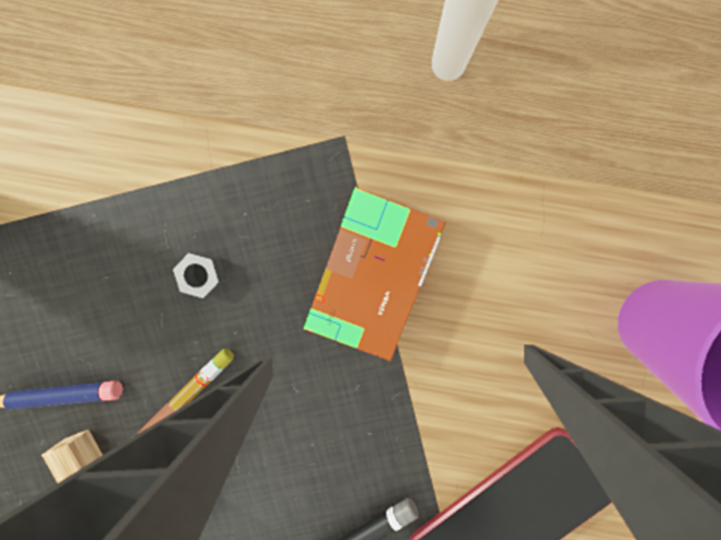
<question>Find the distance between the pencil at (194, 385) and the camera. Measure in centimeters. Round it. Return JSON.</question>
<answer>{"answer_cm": 30}</answer>
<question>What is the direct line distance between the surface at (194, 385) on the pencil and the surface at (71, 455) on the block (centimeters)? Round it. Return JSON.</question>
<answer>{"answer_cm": 9}</answer>
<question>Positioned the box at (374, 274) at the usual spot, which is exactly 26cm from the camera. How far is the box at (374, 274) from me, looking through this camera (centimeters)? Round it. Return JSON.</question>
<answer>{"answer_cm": 26}</answer>
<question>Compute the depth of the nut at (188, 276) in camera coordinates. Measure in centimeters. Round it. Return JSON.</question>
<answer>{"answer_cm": 29}</answer>
